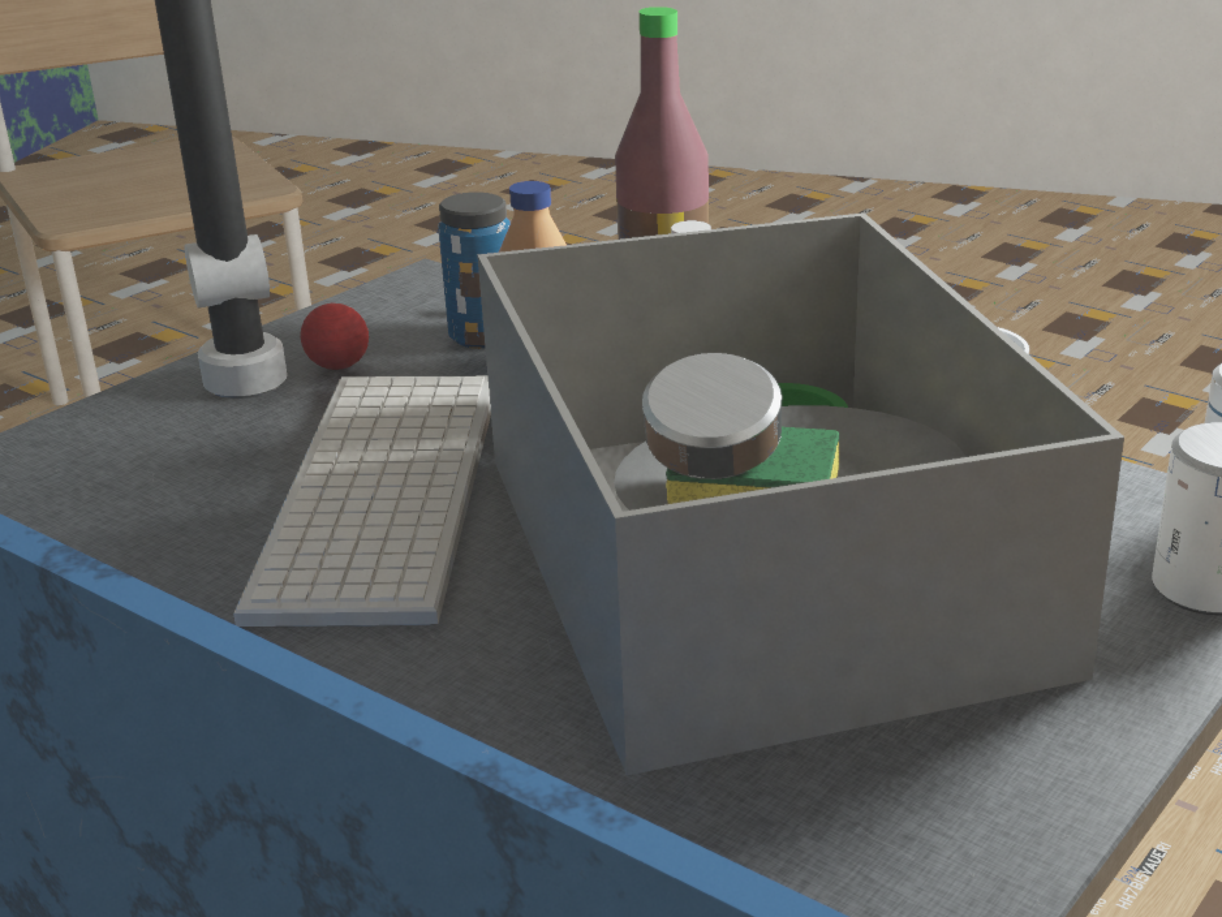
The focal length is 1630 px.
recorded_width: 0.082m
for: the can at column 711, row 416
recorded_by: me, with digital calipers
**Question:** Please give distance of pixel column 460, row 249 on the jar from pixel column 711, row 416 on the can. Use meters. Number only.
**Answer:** 0.499

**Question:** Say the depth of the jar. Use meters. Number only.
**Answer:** 1.384

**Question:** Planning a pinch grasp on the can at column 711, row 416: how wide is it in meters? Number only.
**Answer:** 0.082

